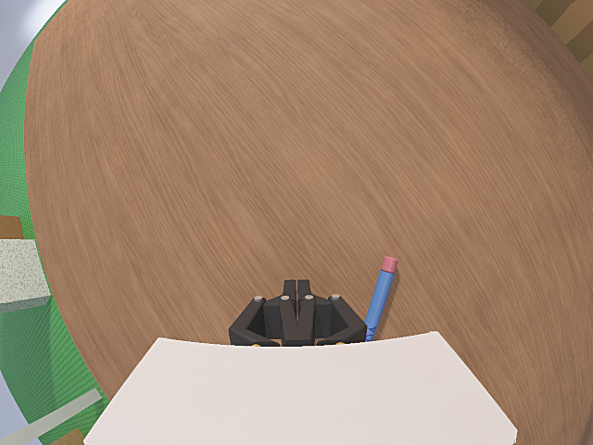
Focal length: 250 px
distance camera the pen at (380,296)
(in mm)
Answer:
That's 155 millimeters.
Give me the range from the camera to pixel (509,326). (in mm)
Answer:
It's 148 millimeters away.
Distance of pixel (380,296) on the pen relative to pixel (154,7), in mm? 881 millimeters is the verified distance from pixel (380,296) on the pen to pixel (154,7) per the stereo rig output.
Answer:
You said it's 881 millimeters.
